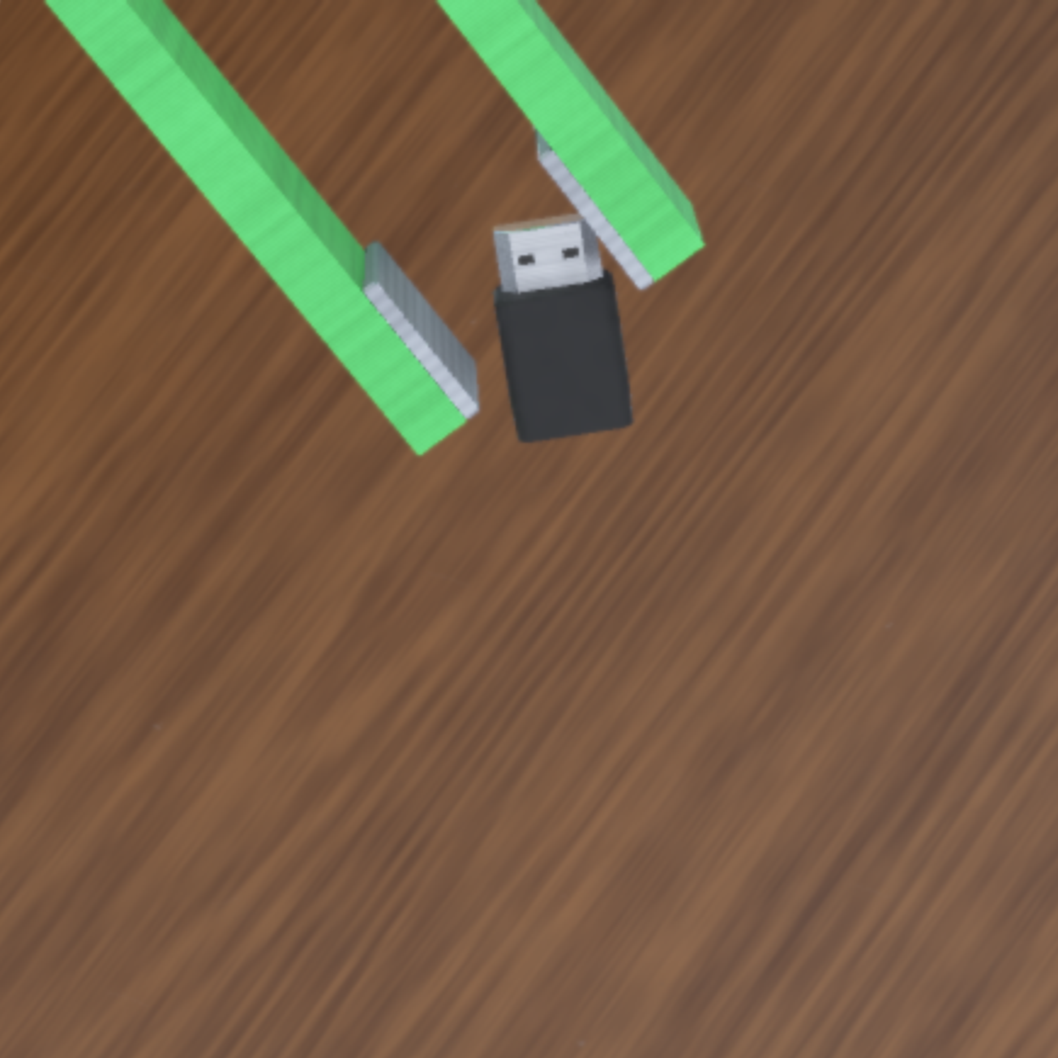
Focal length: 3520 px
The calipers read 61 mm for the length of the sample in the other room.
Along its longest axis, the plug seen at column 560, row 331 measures 30 mm.
